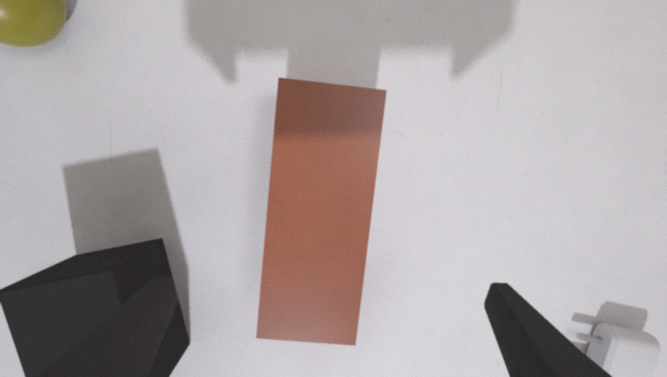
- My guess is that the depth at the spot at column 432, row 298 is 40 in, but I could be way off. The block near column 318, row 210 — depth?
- 6.6 in.
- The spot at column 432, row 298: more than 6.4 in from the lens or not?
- Yes.
